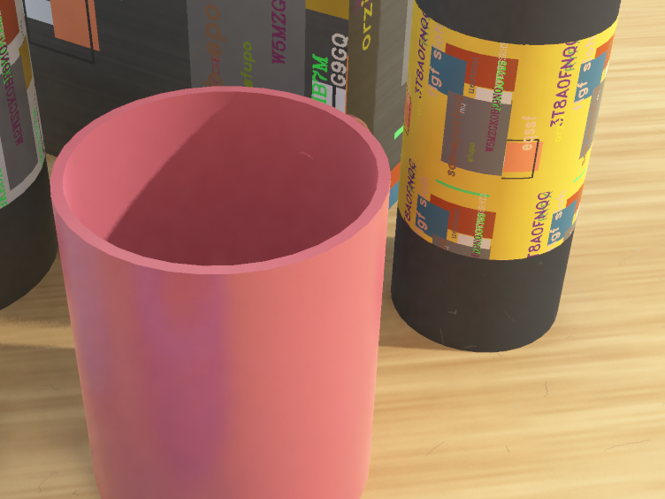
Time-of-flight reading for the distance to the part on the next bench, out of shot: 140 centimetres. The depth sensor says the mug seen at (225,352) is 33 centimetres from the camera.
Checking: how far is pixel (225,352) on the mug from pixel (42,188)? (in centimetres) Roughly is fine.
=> 22
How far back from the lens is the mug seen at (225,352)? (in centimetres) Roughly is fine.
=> 33
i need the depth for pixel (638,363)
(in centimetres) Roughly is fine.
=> 49
